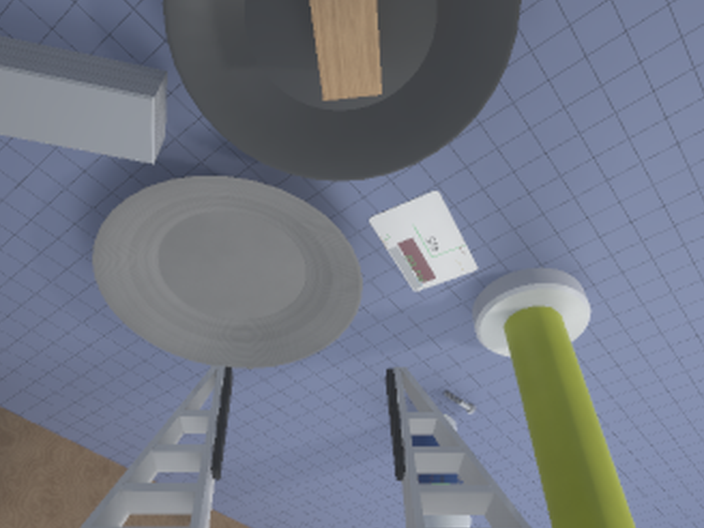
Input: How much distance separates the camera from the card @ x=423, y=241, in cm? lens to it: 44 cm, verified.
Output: 44 centimeters
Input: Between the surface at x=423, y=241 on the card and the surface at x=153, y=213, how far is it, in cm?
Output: 19.5 centimeters
